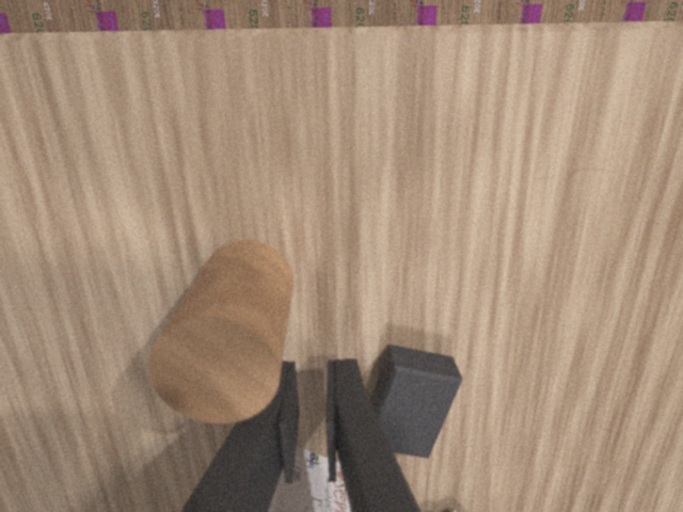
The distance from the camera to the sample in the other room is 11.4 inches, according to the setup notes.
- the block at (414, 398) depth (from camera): 5.5 inches
